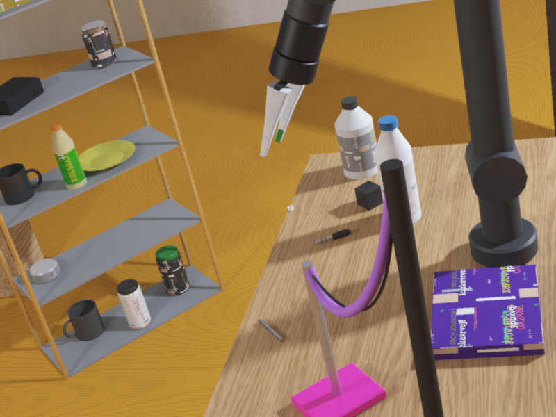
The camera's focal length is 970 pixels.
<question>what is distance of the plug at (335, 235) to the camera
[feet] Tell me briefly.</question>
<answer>5.3 ft.</answer>
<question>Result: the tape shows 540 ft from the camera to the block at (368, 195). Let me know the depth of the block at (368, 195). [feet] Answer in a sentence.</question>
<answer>It looks closer to 5.5 ft, so I'd double-check that 540 ft.</answer>
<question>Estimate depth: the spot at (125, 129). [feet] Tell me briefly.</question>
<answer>14.2 ft, roughly.</answer>
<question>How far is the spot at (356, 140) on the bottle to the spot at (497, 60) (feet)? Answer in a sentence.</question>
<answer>They're about 1.5 ft apart.</answer>
